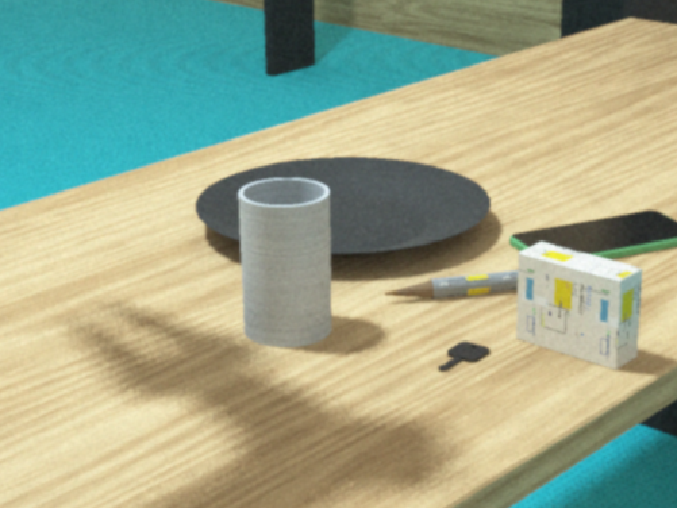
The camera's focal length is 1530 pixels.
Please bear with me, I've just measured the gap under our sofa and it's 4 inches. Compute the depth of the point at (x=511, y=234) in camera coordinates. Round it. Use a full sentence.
Relative to the camera, the point at (x=511, y=234) sits at a depth of 52 inches.
